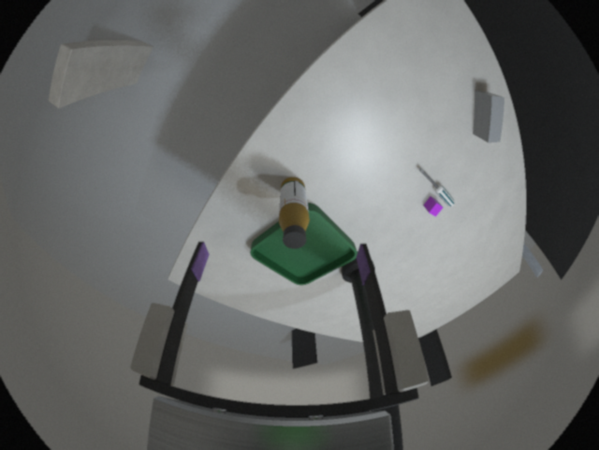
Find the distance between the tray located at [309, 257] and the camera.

48.4 centimetres.

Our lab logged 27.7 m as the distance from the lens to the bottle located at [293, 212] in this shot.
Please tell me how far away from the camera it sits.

That 27.7 m doesn't fit this picture. I'd estimate 27.7 centimetres.

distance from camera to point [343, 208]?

It's 40 centimetres away.

